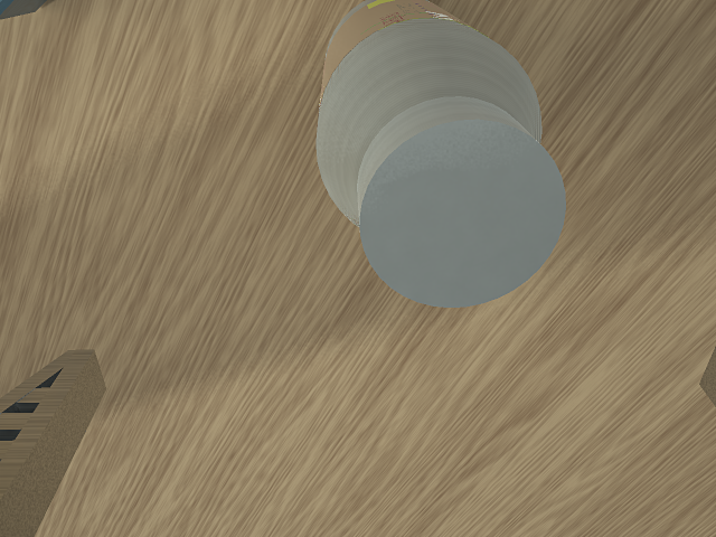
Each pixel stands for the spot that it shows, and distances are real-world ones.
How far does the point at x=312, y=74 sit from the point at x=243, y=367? 0.125 metres
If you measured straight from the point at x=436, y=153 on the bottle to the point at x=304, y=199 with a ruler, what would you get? 0.129 metres
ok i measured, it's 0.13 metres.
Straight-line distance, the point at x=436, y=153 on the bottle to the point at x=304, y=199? 0.13 metres
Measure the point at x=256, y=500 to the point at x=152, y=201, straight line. 0.165 metres
